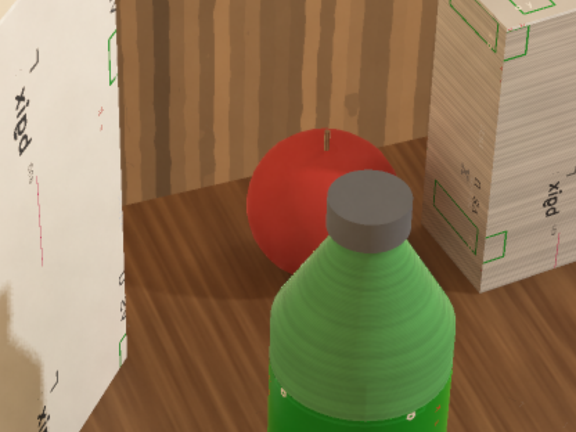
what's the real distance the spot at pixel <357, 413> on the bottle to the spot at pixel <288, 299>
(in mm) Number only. 48
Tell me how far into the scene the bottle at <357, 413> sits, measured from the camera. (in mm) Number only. 852
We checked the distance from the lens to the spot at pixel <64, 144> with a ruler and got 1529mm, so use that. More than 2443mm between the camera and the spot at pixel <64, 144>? no
